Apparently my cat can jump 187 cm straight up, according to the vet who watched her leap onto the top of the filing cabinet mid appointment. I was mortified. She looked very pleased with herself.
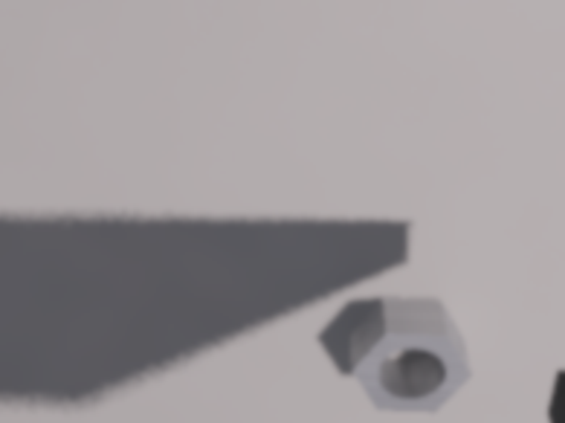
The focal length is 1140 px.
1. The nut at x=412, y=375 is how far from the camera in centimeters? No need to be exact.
19 cm
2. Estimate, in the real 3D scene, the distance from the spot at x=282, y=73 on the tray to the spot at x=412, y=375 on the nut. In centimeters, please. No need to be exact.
6 cm
